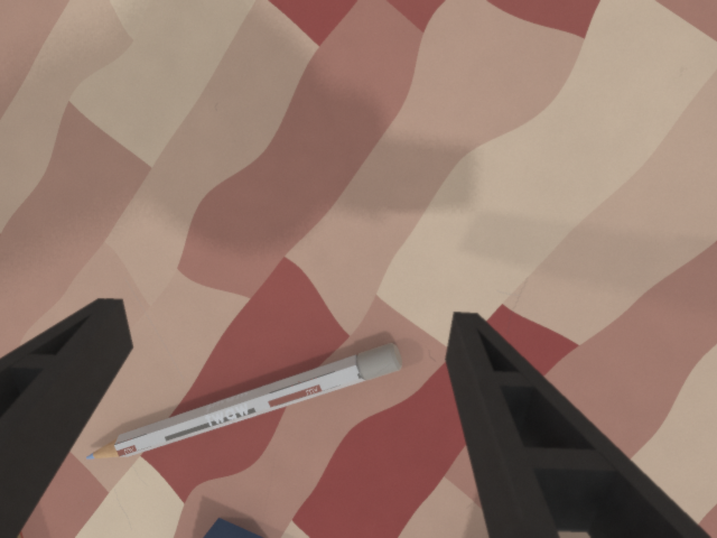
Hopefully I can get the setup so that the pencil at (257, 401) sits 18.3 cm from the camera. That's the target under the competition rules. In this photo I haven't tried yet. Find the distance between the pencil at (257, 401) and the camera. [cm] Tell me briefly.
Measured from the camera, the pencil at (257, 401) is 16.2 centimetres away.
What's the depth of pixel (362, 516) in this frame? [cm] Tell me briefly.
Measured from the camera, pixel (362, 516) is 16.8 centimetres away.
